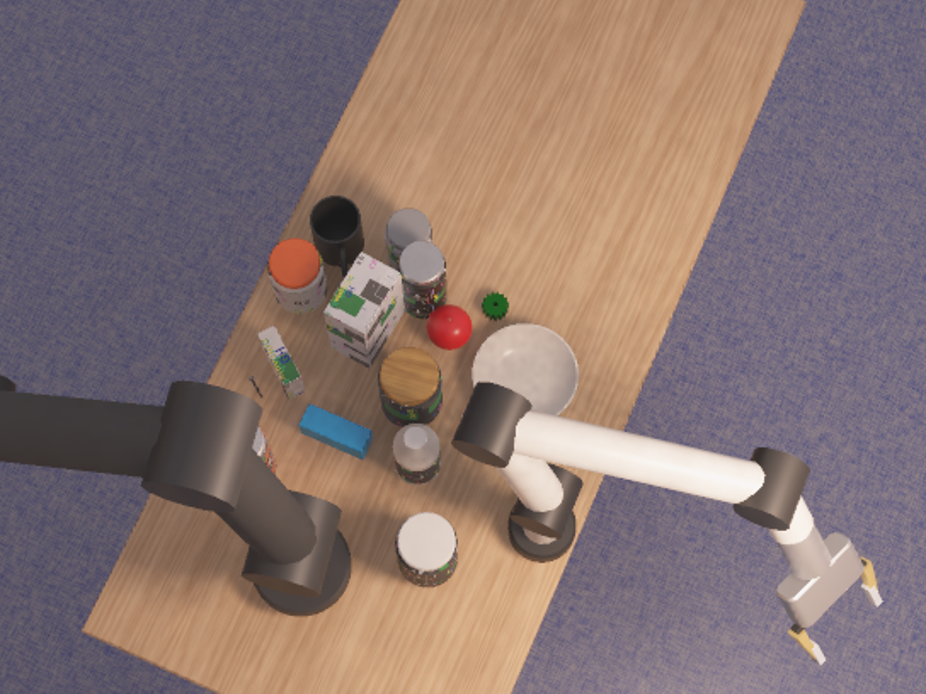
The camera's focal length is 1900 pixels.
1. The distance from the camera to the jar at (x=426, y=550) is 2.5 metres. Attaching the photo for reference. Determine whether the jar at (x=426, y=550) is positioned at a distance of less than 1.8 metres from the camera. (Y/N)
N
